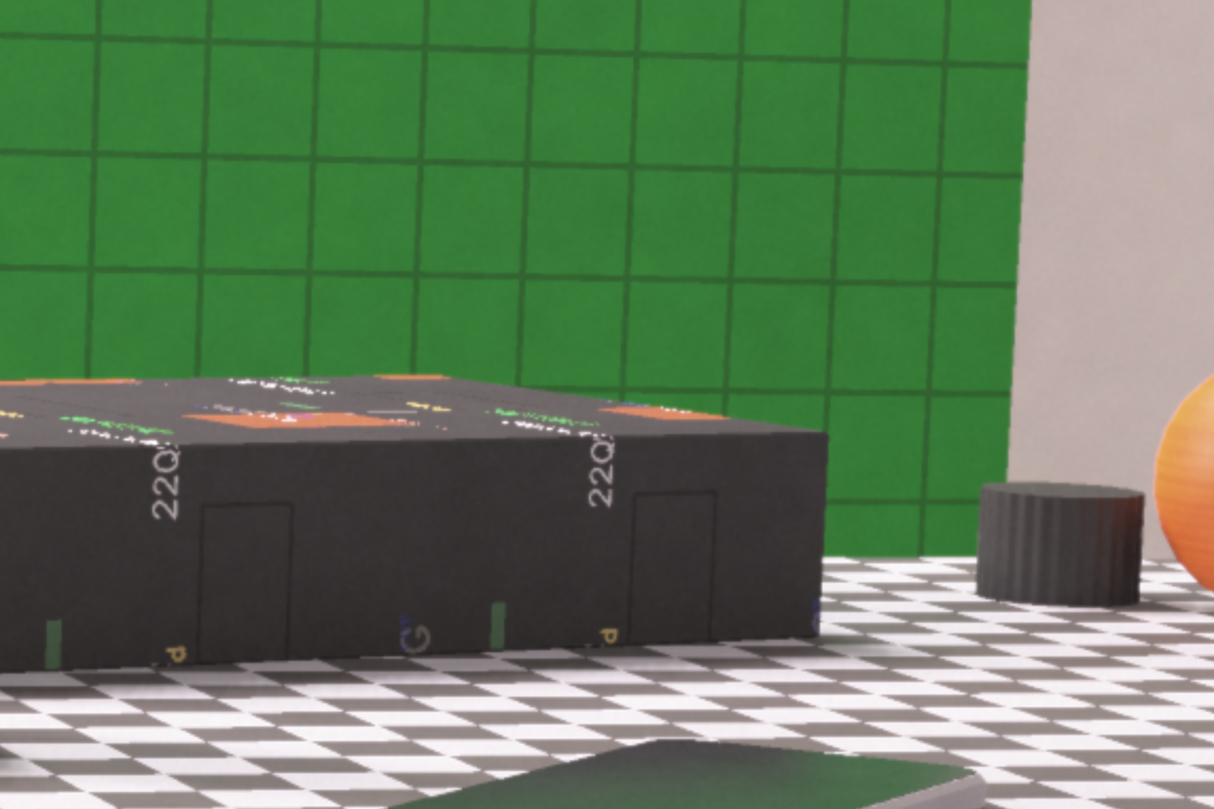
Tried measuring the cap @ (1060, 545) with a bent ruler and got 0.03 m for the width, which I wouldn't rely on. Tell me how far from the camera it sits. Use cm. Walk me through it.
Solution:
Physical size ≈ 4.3 cm
Endpoints: (979, 540), (1140, 549)
Size in the image = √((1140 - 979)² + (549 - 540)²) = 161 px
Focal length ≈ 5980 px
Distance = focal length · physical size / size in the image = 5980 · 4.3 / 161 = 159.7 cm
